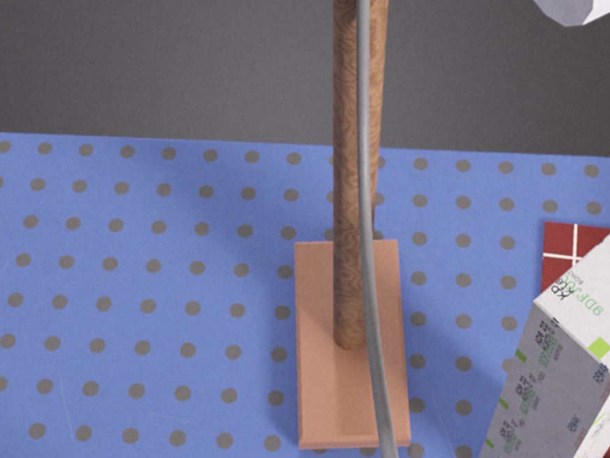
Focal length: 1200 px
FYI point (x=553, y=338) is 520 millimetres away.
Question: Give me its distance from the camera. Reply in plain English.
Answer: It's 520 millimetres away.

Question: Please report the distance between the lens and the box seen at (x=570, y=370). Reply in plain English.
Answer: That's 527 millimetres.

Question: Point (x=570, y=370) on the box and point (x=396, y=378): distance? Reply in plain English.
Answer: Straight line: 220 millimetres.

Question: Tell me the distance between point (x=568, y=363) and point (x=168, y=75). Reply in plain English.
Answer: It comes to 1782 millimetres.

